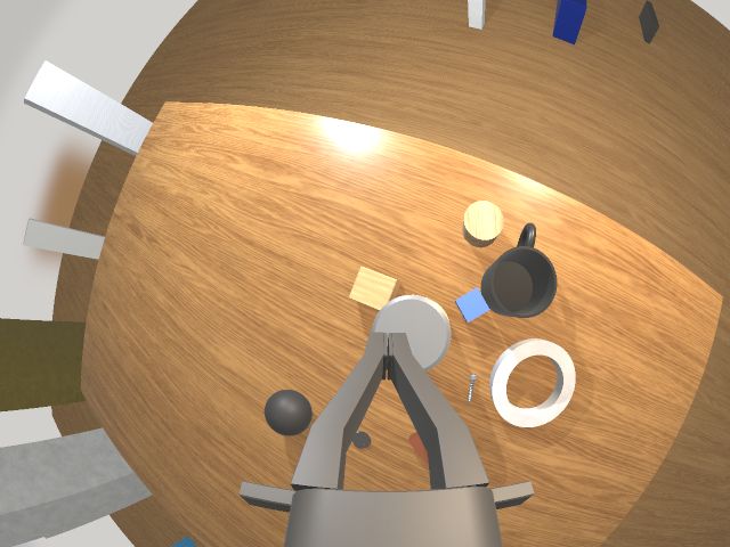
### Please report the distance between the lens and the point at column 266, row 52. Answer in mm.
The camera is 1753 millimeters from the point at column 266, row 52.

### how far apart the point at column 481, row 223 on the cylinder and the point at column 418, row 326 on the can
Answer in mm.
About 147 millimeters, straight-line.

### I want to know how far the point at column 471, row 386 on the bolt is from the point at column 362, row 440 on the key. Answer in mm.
Around 166 millimeters.

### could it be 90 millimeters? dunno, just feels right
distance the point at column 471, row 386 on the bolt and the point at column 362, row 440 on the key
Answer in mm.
Somewhere around 166 millimeters.

